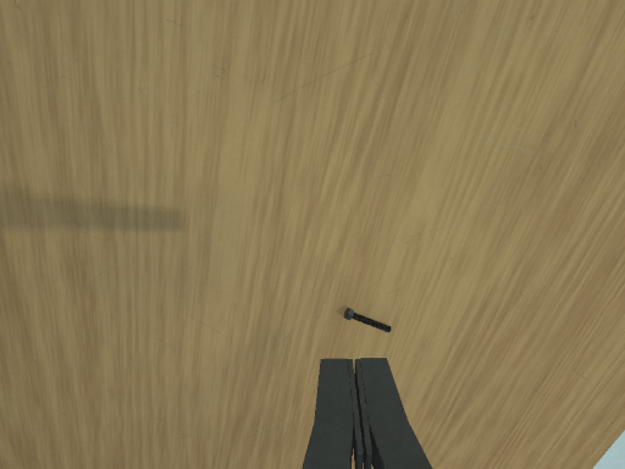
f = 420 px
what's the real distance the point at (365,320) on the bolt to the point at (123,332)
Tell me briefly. Looks like 141 mm.
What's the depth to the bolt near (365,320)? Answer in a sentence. The bolt near (365,320) sits about 241 mm away.
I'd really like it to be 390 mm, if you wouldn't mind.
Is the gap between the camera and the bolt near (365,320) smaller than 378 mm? yes
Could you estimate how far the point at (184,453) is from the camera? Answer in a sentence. That's 301 mm.
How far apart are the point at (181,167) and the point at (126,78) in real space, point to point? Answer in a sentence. I get 44 mm.
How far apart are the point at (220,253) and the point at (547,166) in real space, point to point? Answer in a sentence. They're about 169 mm apart.
